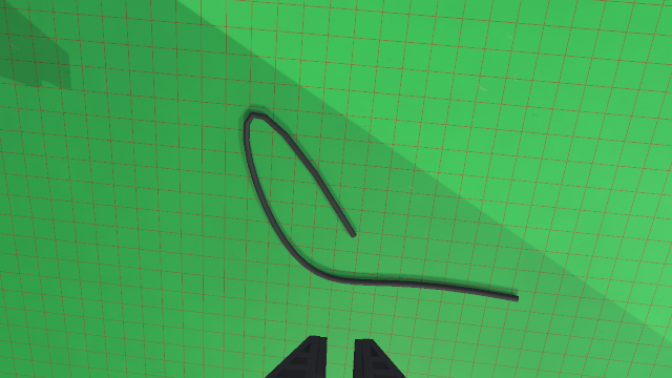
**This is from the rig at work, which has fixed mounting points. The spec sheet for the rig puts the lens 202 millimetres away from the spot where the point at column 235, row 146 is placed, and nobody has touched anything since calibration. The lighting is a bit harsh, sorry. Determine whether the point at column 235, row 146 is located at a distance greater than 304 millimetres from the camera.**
No

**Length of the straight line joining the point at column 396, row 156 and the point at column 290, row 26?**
71 millimetres

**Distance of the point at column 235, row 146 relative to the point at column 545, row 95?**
134 millimetres

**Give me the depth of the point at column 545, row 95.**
186 millimetres

